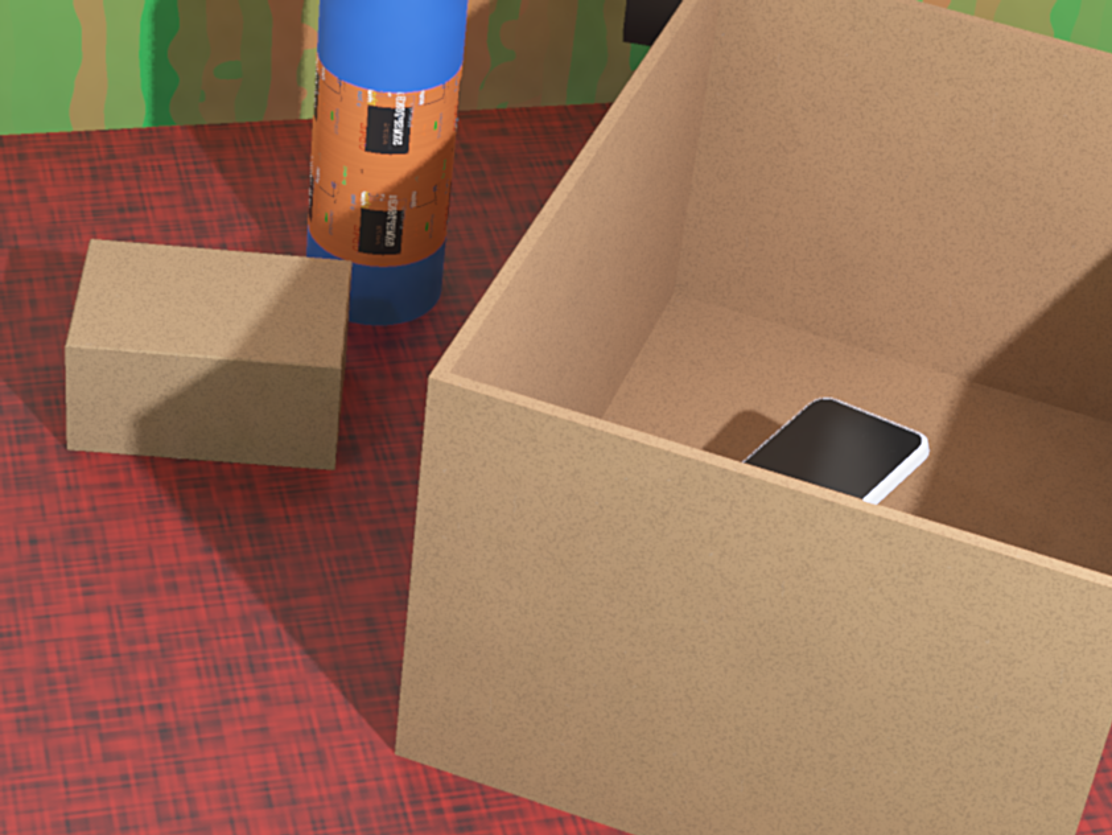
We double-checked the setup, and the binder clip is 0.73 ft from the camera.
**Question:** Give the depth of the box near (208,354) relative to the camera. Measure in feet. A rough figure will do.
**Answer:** 4

